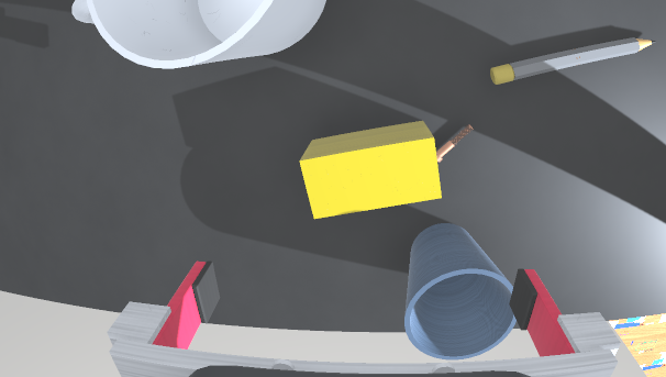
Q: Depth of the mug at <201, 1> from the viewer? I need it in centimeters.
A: 22.2 centimeters
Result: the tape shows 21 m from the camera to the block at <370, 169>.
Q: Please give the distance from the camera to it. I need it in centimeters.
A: That 21 m doesn't fit this picture. I'd estimate 20.7 centimeters.
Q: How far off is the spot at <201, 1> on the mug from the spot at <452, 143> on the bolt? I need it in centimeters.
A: 18.2 centimeters
